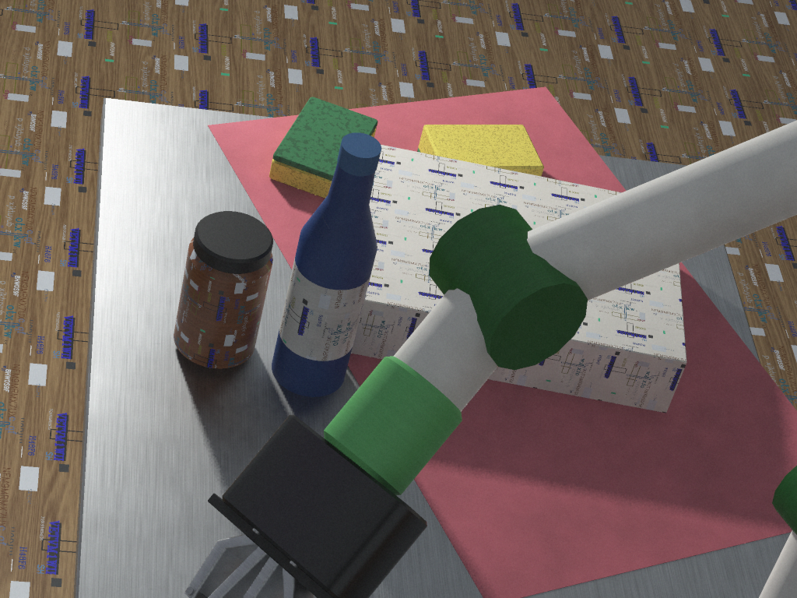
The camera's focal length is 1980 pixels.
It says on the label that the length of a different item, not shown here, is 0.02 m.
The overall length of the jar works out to 0.13 m.
